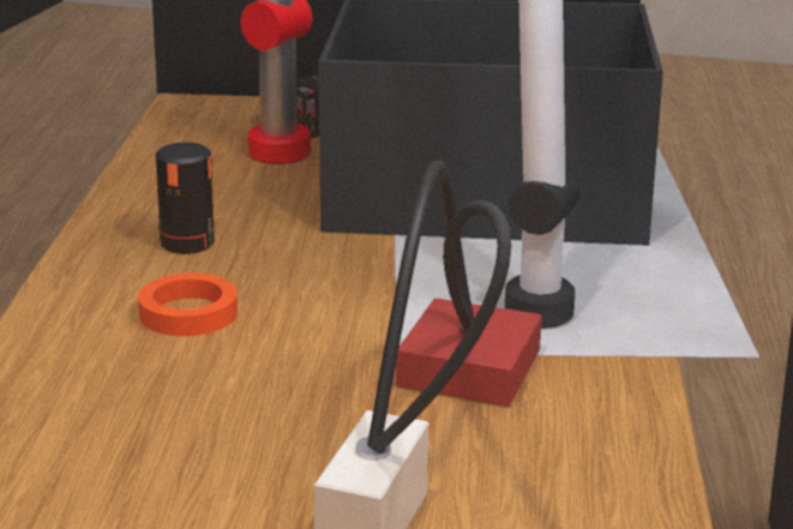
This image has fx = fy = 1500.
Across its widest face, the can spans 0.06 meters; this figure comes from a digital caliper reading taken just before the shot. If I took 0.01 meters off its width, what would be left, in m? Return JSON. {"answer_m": 0.05}
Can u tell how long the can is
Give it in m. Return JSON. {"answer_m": 0.13}
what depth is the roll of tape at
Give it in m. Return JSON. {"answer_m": 1.5}
